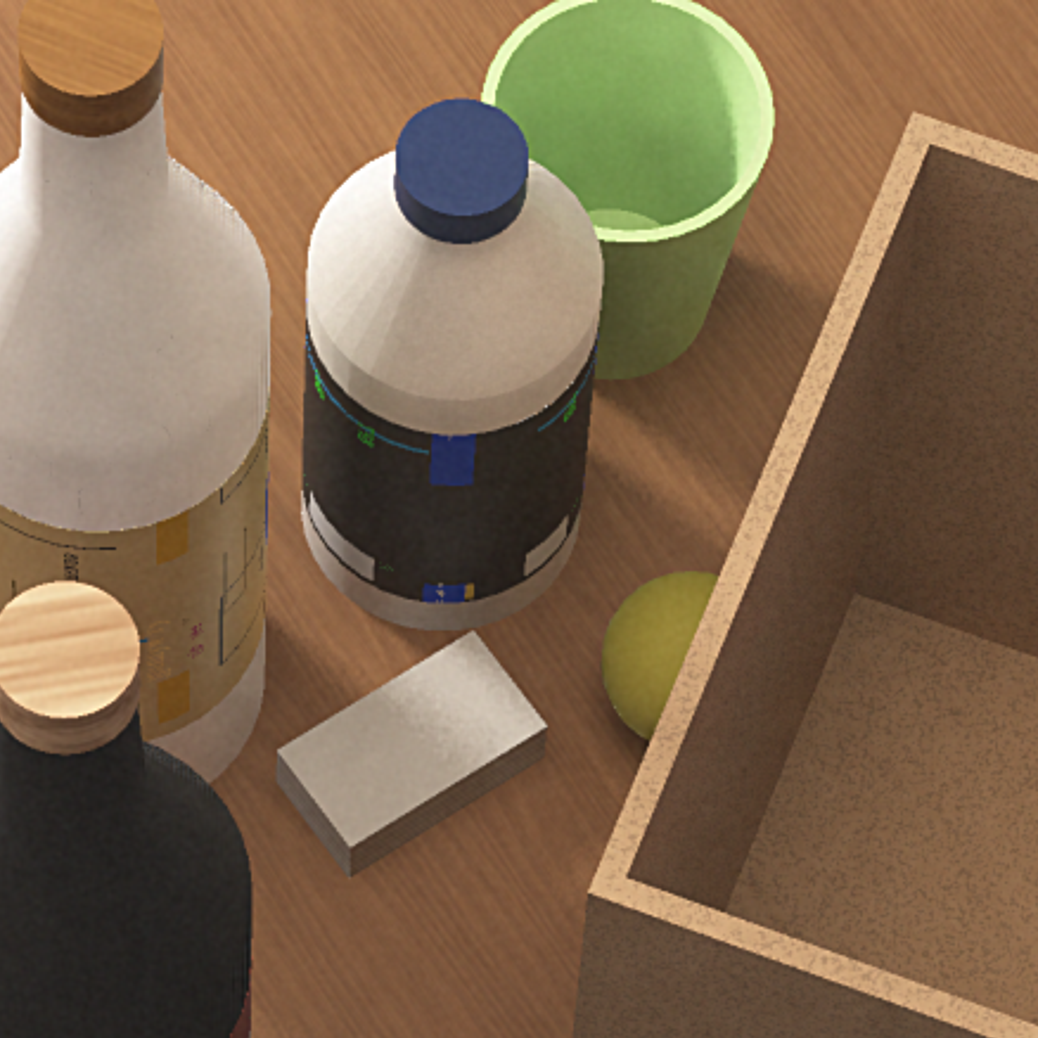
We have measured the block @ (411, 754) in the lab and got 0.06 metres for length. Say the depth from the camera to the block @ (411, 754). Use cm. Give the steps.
Real size ≈ 6.0 cm (given)
Edge pixels: (305, 819), (517, 688)
Size in pixels = √((517 - 305)² + (819 - 688)²) = 249 px
Focal length ≈ 7970 px
Depth = focal length · real size / size in pixels = 7970 · 6.0 / 249 = 192.0 cm
